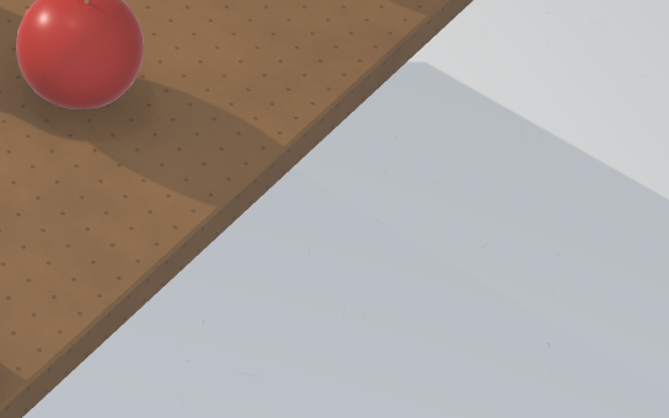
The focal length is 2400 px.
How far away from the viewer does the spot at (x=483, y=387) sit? 7.7 feet
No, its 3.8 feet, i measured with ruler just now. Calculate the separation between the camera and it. 3.8 feet
